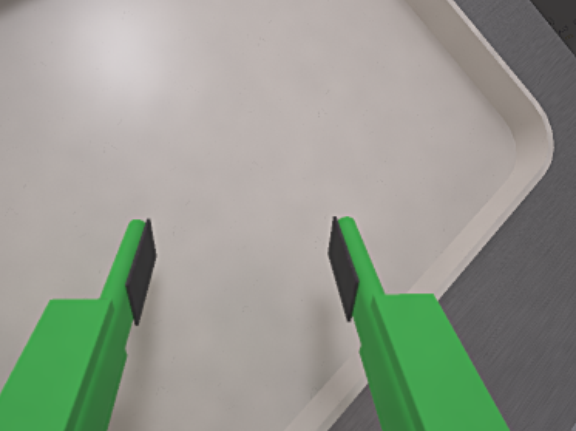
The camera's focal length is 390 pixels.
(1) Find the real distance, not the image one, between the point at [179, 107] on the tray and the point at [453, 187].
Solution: approximately 16.1 centimeters
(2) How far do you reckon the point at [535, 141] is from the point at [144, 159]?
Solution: approximately 22.4 centimeters
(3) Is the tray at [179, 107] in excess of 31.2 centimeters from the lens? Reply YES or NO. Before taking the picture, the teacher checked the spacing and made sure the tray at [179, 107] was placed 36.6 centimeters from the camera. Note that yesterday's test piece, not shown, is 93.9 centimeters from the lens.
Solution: YES
